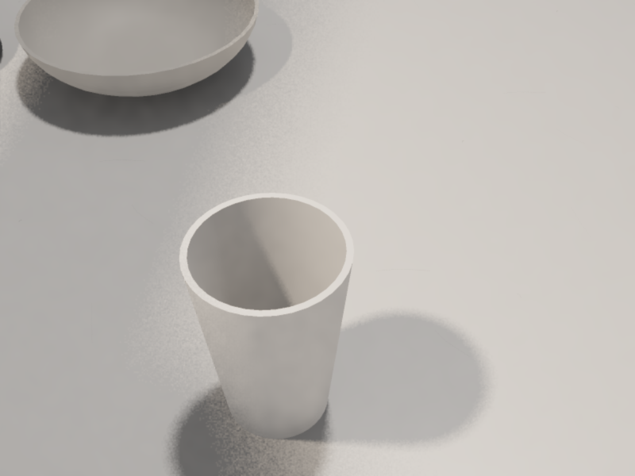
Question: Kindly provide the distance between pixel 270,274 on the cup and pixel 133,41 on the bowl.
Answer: 33.9 cm

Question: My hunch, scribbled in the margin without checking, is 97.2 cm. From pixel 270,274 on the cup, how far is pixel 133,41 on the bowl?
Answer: 33.9 cm

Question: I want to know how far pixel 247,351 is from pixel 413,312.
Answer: 14.1 cm

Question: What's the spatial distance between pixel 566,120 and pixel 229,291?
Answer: 30.8 cm

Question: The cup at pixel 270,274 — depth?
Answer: 37.8 cm

